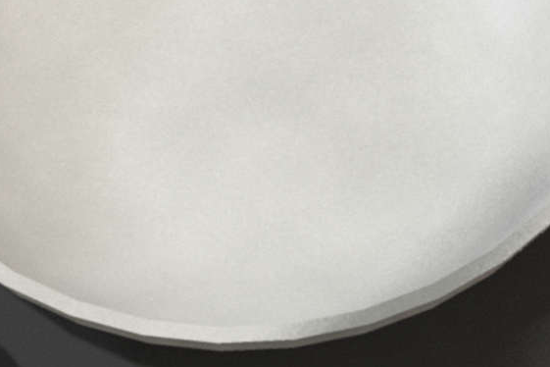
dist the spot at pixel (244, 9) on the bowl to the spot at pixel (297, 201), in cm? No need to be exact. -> 4 cm.
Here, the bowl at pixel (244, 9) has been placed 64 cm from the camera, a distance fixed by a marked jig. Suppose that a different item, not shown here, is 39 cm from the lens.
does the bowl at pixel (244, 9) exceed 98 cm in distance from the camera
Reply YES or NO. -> NO.
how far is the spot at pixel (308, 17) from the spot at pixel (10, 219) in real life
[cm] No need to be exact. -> 7 cm.
